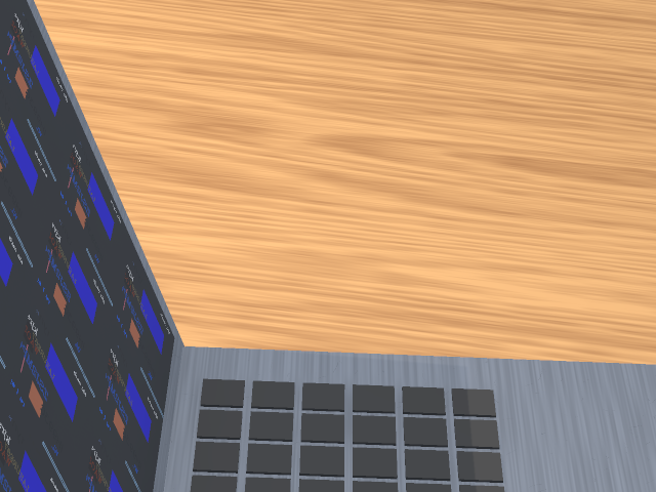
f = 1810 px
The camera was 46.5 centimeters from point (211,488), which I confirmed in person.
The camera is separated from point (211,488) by 46.5 centimeters.
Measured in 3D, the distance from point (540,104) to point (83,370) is 29.4 centimeters.
